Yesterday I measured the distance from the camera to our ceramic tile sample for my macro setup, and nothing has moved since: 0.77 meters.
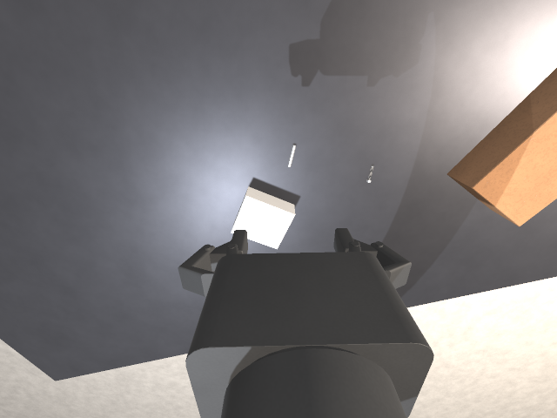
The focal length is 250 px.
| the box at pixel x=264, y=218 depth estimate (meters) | 0.355 |
